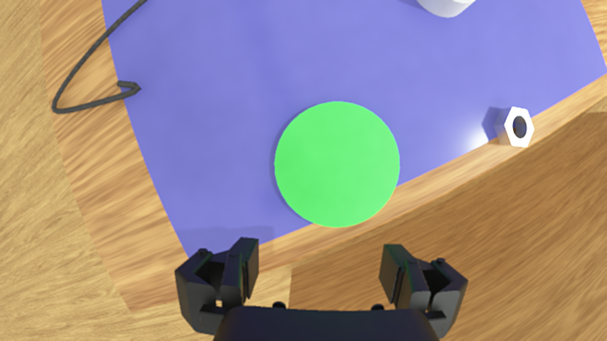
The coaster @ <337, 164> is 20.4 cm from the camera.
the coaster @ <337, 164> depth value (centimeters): 20.4
